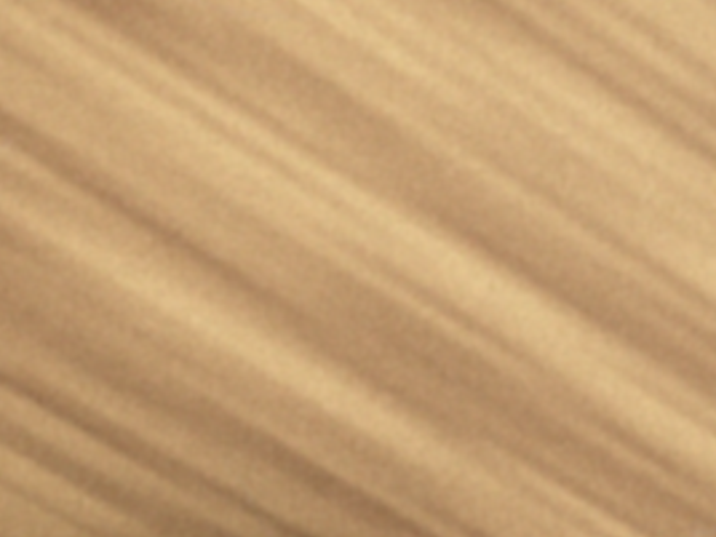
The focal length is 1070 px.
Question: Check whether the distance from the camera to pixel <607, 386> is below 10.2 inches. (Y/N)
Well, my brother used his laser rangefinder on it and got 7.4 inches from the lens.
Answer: Y.

